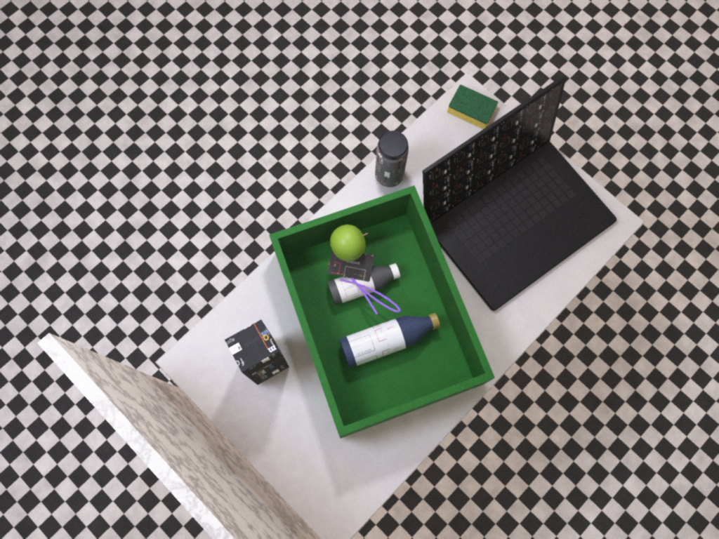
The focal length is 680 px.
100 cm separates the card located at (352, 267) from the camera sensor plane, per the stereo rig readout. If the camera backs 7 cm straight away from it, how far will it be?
Going by the figure you gave, it's 107 cm.
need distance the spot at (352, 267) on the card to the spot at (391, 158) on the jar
The spot at (352, 267) on the card and the spot at (391, 158) on the jar are 17 cm apart.
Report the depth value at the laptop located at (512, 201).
The depth of the laptop located at (512, 201) is 107 cm.
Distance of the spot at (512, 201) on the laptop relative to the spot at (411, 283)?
The segment joining the spot at (512, 201) on the laptop and the spot at (411, 283) has a length of 21 cm.
